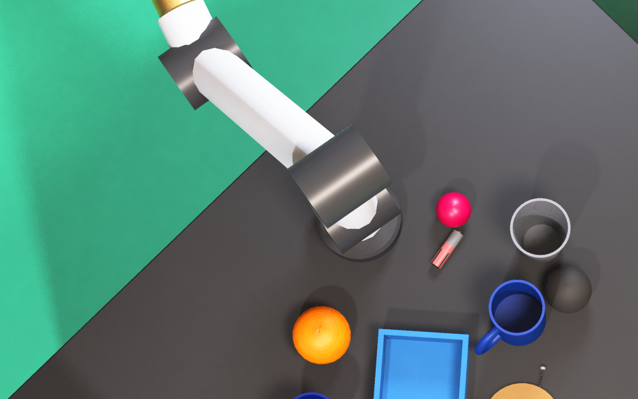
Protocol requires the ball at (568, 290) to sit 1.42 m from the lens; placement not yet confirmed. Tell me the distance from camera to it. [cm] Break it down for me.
Real size ≈ 5.6 cm
Endpoints: (544, 292), (591, 287)
Size in the image = √((591 − 544)² + (292 − 287)²) = 47 px
Focal length ≈ 2450 px
Distance = focal length × real size ÷ size in the image = 2450 × 5.6 ÷ 47 = 291.9 cm
